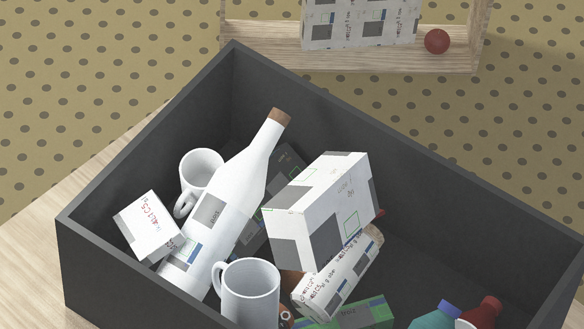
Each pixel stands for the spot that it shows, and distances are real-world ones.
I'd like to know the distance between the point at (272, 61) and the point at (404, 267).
0.36 meters
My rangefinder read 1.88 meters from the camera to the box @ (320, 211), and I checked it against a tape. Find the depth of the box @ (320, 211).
1.88 meters
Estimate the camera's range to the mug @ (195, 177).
2.15 meters
